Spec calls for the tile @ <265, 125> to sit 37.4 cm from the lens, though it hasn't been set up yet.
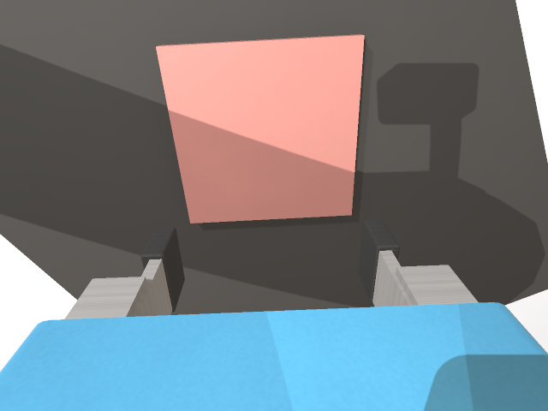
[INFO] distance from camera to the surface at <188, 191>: 19.7 cm.
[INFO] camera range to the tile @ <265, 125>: 17.9 cm.
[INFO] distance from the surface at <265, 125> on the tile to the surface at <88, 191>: 11.3 cm.
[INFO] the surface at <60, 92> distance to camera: 17.6 cm.
